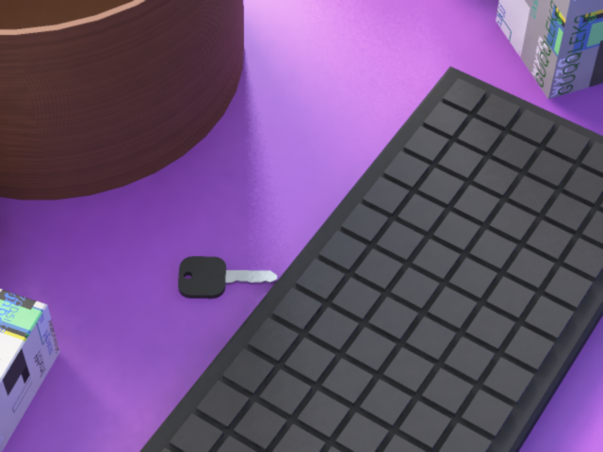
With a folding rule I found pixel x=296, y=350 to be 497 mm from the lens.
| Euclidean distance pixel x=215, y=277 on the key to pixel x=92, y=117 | 78 mm. |
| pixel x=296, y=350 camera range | 497 mm. |
